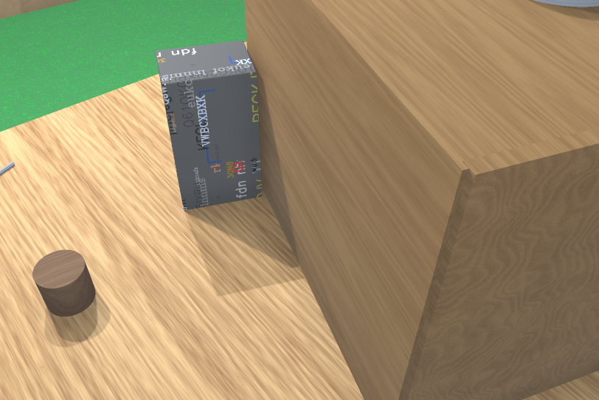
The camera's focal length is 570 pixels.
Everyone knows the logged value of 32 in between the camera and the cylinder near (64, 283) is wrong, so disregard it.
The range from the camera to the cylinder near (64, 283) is 21 in.
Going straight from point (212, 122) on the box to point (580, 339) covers 15 in.
